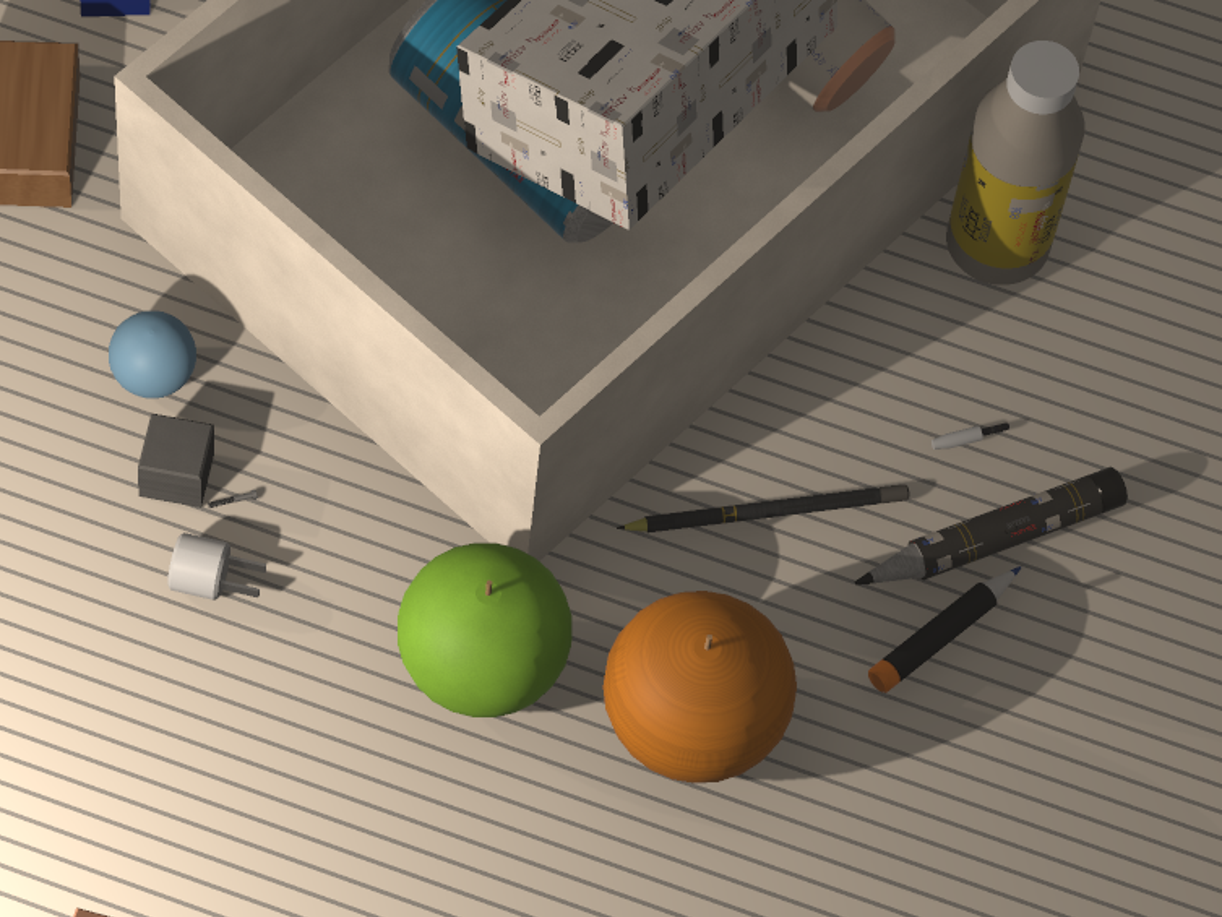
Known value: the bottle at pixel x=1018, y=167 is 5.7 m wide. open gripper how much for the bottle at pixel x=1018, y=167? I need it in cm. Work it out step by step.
5.7 m can't be right, so I'll go by the picture.
Depth ≈ 210.0 cm
Opposite edges: (968, 147), (1071, 177)
Size in the image = sqrt((1071 - 968)^2 + (177 - 147)^2) = 107 px
Focal length ≈ 4700 px
Actual size = depth * size in the image / focal length = 210.0 * 107 / 4700 = 4.8 cm
